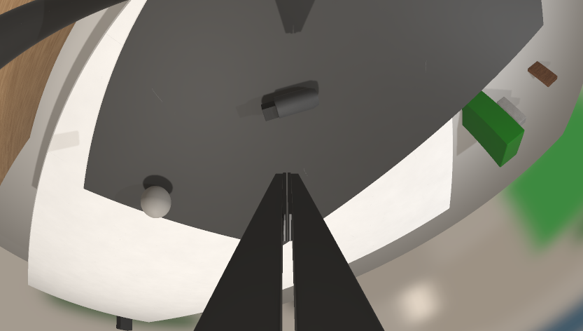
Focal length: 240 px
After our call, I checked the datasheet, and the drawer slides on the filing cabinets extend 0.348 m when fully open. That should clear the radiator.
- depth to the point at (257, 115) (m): 0.228
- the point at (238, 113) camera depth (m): 0.222
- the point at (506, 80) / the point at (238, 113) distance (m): 2.227
